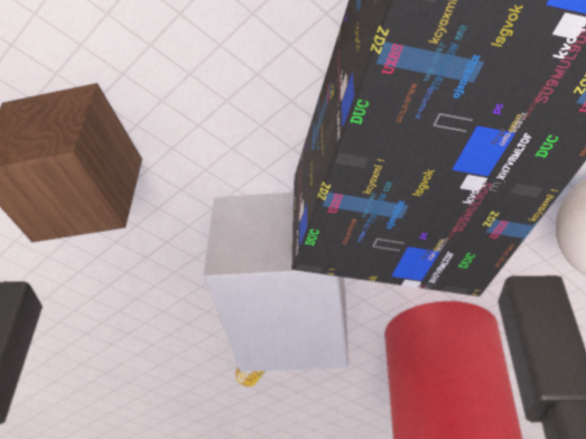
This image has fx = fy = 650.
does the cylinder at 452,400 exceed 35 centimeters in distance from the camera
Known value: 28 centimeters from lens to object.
no
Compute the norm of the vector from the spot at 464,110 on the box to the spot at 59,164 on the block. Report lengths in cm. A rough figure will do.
I get 12 centimeters.
